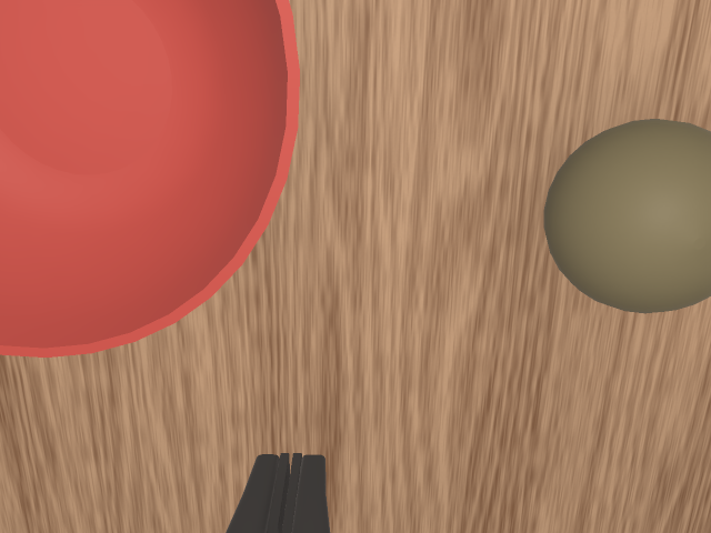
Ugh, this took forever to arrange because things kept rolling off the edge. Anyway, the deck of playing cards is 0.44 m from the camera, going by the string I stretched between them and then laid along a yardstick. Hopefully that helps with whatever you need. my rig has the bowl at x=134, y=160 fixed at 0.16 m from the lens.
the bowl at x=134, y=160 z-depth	0.16 m
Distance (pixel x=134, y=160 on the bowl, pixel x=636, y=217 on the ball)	0.129 m
